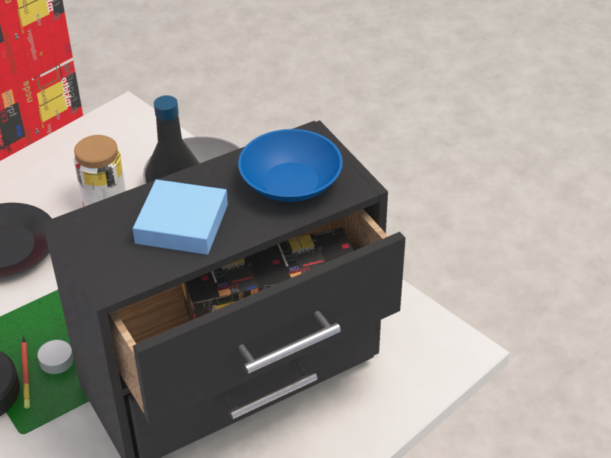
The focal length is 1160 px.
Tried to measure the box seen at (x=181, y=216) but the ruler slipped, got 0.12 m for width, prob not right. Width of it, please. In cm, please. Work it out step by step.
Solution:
Depth: about 128.7 cm
Opposite edges: (140, 210), (220, 222)
Size in pixels = sqrt((220 - 140)^2 + (222 - 210)^2) = 81 px
True size = depth * size in pixels / focal length = 128.7 * 81 / 1160 = 9.0 cm
